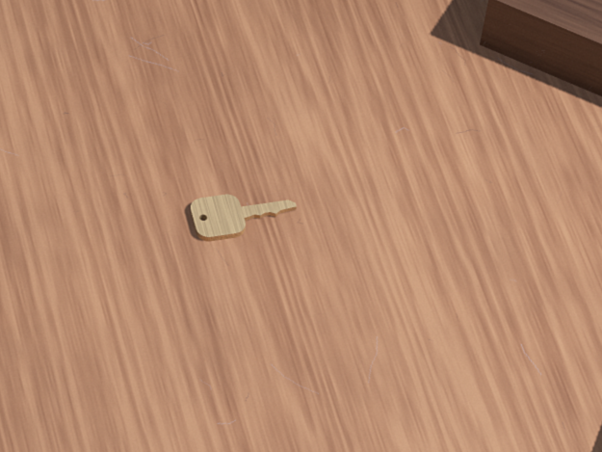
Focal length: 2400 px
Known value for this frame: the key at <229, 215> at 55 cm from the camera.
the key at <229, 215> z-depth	55 cm
